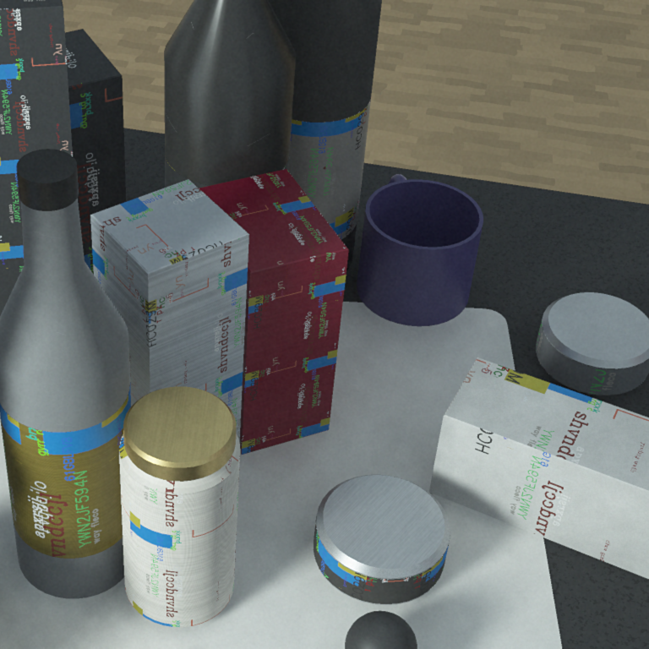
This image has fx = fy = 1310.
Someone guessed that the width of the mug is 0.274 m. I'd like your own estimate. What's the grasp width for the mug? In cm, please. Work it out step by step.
Depth ≈ 100.7 cm
Opposite edges: (361, 241), (474, 263)
Size in the image = sqrt((474 - 361)^2 + (263 - 241)^2) = 115 px
Physical size = depth * size in the image / focal length = 100.7 * 115 / 1310 = 8.8 cm
